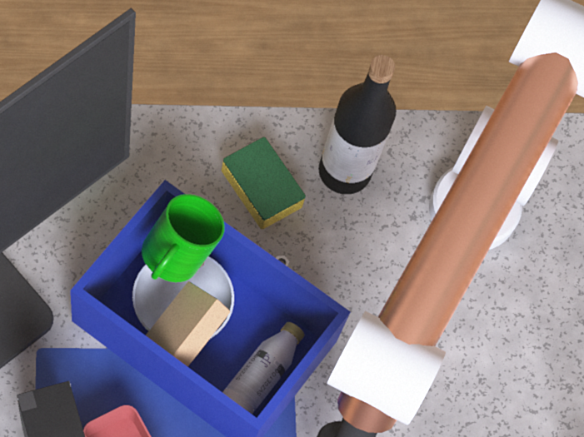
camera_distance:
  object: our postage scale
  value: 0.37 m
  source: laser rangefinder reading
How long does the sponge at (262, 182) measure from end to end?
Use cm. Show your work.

Distance ≈ 208.9 cm
Edges: (240, 149), (285, 215)
Size in the image = sqrt((285 - 240)^2 + (215 - 149)^2) = 80 px
Focal length ≈ 1510 px
Physical size = distance * size in the image / focal length = 208.9 * 80 / 1510 = 11.1 cm
